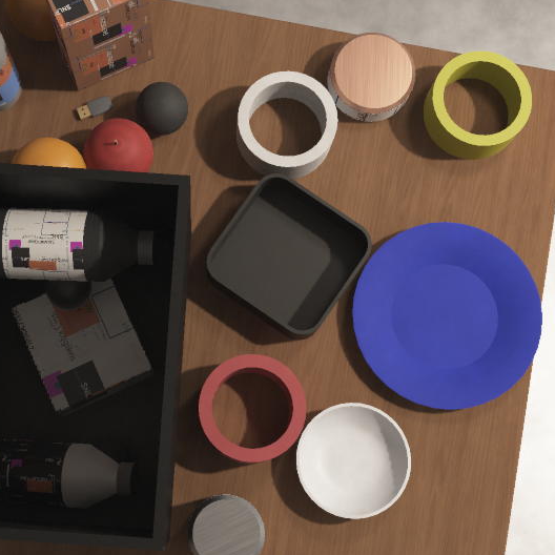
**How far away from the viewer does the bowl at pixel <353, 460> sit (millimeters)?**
~1141 mm

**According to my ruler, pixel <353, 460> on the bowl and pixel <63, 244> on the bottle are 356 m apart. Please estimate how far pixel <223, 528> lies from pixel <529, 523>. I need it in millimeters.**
~977 mm

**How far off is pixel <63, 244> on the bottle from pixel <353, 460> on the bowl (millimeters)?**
It looks closer to 356 mm, so I'd double-check that 356 m.

